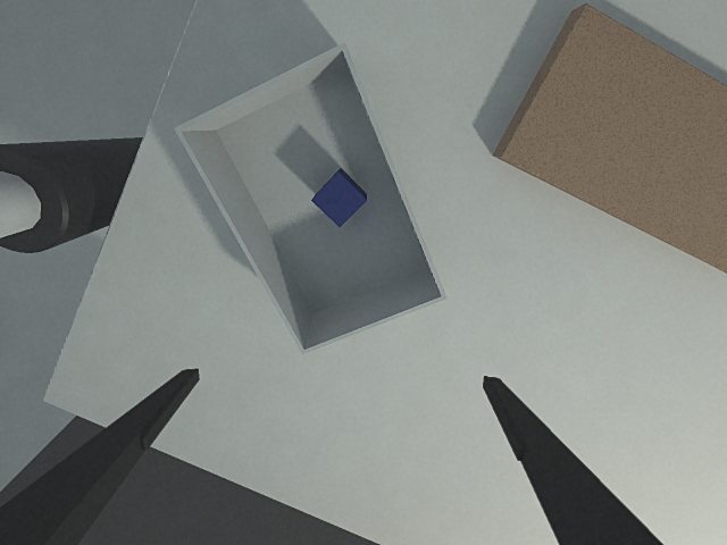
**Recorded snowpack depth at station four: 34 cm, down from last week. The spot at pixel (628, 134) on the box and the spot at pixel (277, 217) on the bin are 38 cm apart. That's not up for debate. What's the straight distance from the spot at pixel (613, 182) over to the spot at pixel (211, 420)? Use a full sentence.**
A string stretched from the spot at pixel (613, 182) to the spot at pixel (211, 420) would measure 59 cm.

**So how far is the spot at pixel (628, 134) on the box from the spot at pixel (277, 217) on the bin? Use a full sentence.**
As the crow flies, the spot at pixel (628, 134) on the box to the spot at pixel (277, 217) on the bin is 38 cm.

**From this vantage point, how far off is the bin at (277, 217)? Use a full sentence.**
The range from the camera to the bin at (277, 217) is 46 cm.

